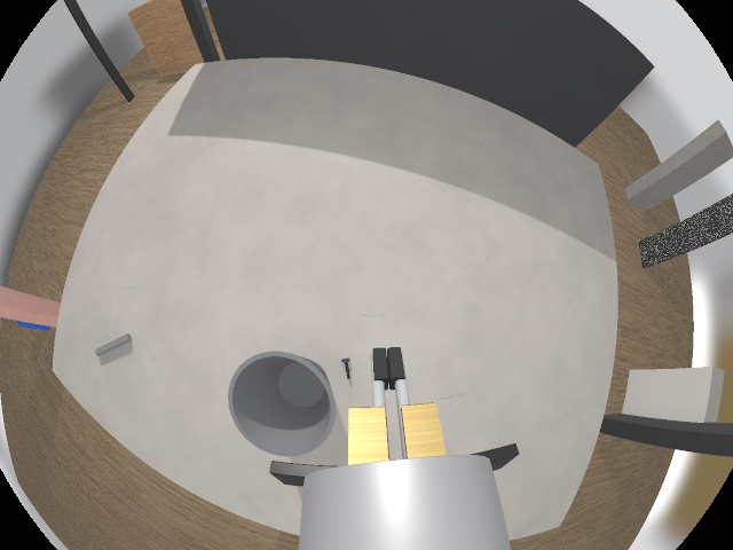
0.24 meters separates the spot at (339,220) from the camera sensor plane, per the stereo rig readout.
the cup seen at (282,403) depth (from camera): 0.185 meters
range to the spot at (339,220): 0.24 meters
